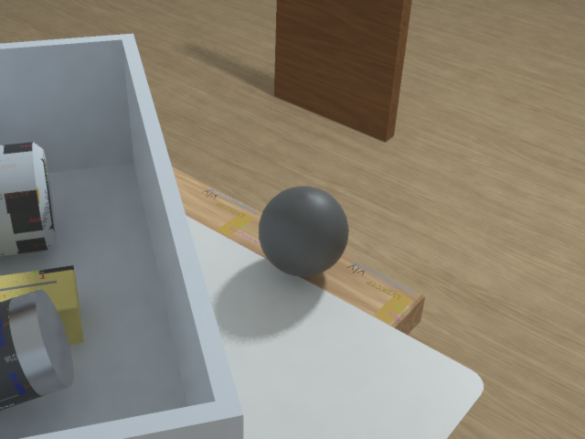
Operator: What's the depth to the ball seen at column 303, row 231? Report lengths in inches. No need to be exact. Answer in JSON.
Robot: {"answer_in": 22}
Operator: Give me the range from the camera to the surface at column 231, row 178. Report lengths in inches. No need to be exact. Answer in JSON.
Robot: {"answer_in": 79}
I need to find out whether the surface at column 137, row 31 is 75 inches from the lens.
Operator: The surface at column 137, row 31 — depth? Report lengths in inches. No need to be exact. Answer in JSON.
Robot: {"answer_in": 107}
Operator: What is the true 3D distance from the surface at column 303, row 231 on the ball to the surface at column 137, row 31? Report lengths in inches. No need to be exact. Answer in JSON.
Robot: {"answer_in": 92}
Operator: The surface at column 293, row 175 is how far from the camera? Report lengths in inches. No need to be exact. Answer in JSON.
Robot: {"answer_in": 80}
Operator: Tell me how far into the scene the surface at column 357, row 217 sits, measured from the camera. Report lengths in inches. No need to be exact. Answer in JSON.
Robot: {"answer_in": 75}
